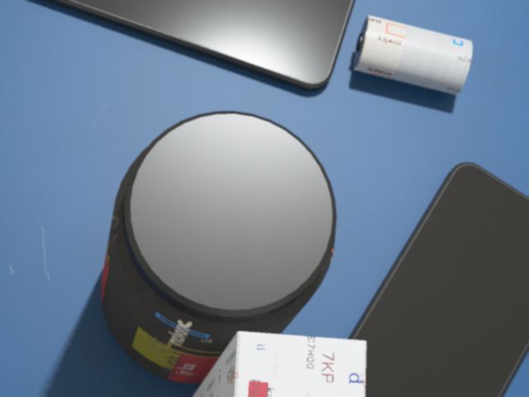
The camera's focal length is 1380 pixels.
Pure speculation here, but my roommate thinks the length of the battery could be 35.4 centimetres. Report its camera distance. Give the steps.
Physical span ~ 5.3 cm
Opposite edges: (357, 41), (468, 69)
Span in pixels = sqrt((468 - 357)**2 + (69 - 41)**2) = 114 px
Distance from the camera = focal length * physical span / span in pixels = 1380 * 5.3 / 114 = 64.2 cm
